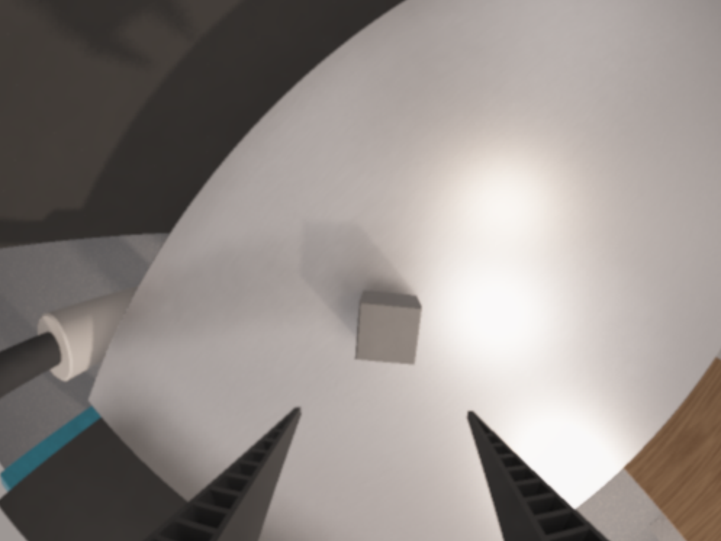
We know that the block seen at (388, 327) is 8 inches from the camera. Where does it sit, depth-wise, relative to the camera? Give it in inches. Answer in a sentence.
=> That's 8 inches.
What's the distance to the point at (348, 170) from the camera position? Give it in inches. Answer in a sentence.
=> That's 9 inches.
